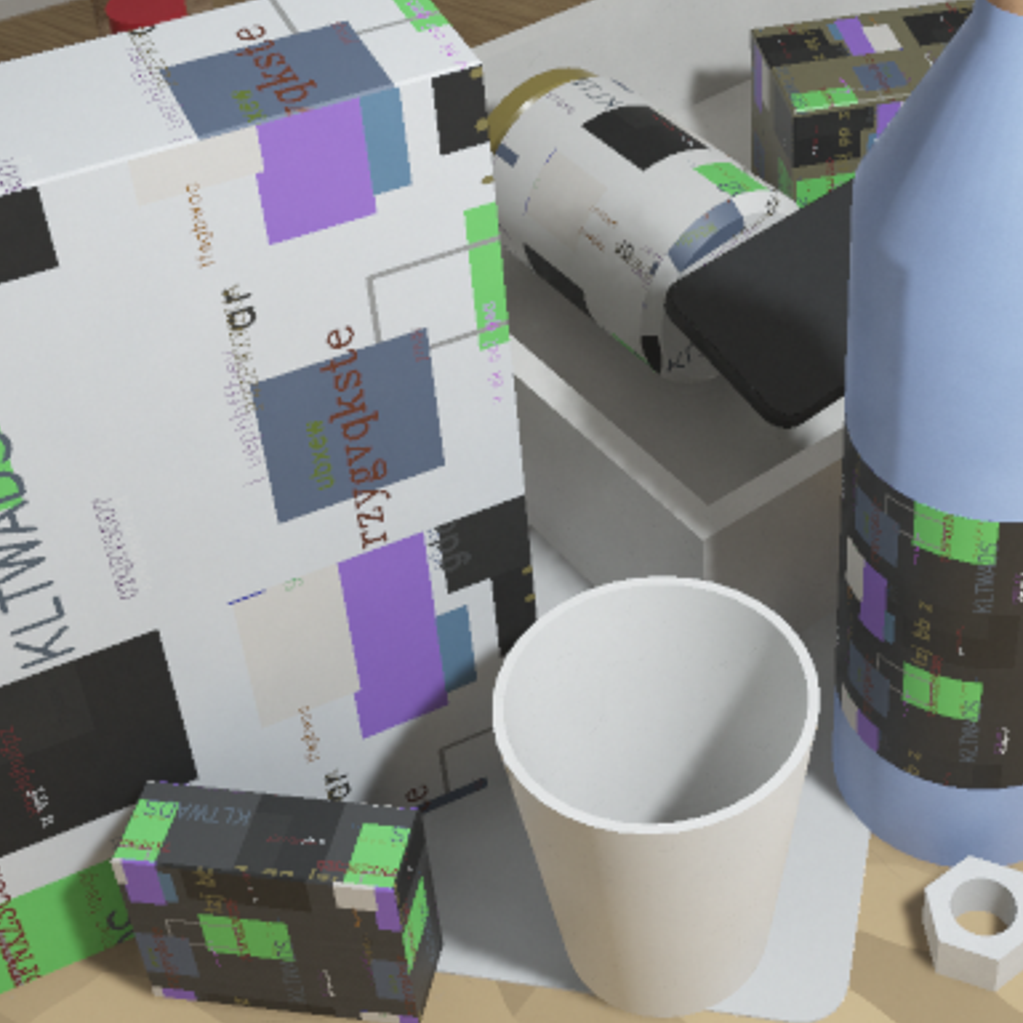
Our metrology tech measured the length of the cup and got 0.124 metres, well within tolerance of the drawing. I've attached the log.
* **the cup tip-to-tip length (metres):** 0.124
